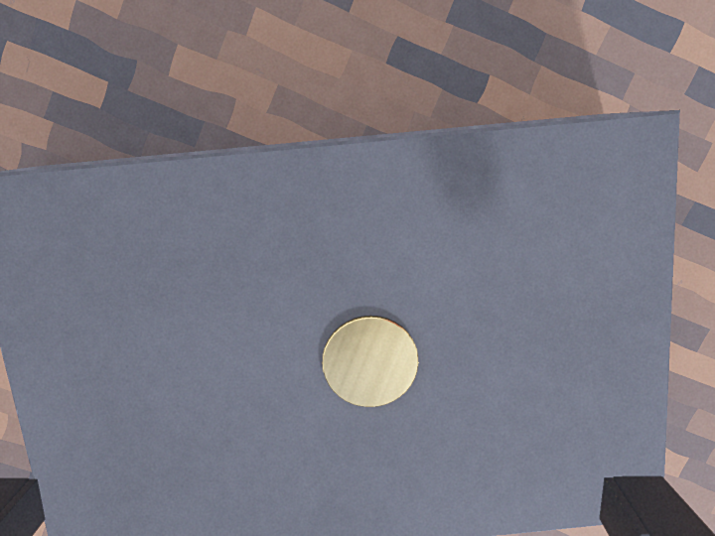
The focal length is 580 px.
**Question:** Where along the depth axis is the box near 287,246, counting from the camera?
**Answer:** 14.1 centimetres

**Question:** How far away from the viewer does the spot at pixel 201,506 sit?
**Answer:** 15.7 centimetres

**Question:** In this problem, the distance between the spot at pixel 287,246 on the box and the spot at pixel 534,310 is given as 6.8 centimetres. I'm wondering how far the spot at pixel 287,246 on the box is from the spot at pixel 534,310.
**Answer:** 6.8 centimetres

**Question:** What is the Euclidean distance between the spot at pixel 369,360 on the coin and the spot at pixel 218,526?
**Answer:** 6.8 centimetres

